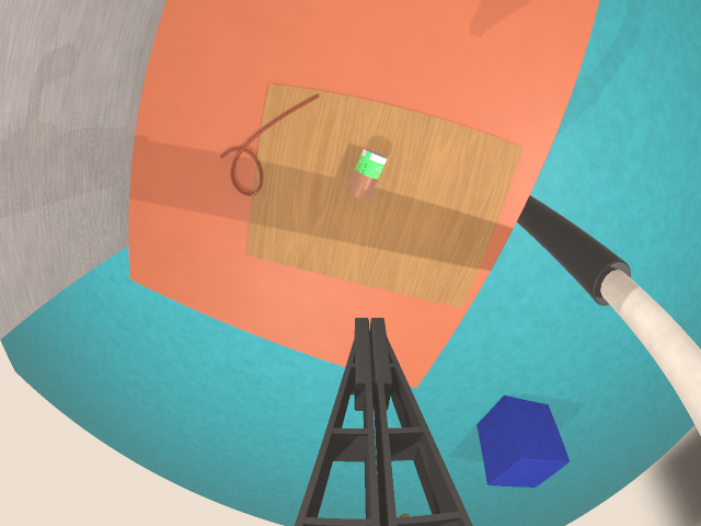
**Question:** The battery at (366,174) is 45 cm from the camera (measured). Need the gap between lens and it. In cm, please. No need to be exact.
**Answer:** 45 cm

